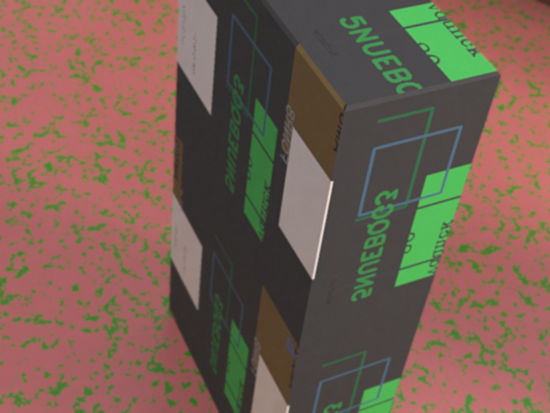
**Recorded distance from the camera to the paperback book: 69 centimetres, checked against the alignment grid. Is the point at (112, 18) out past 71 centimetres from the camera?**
Nope.

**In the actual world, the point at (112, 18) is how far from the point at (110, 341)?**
20.7 centimetres.

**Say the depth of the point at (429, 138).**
21.8 centimetres.

